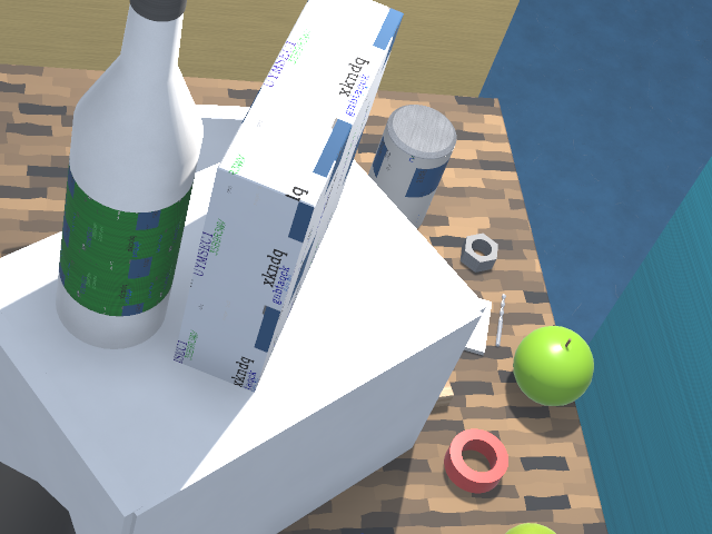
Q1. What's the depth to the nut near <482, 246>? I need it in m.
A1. Approx. 1.328 metres.

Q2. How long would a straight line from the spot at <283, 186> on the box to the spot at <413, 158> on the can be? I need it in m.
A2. Approx. 0.462 metres.

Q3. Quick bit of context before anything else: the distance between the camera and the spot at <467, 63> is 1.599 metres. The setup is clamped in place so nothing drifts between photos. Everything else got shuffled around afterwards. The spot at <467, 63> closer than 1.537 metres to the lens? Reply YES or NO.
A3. NO.

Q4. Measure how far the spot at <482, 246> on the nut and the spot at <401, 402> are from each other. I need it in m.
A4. Approx. 0.33 metres.

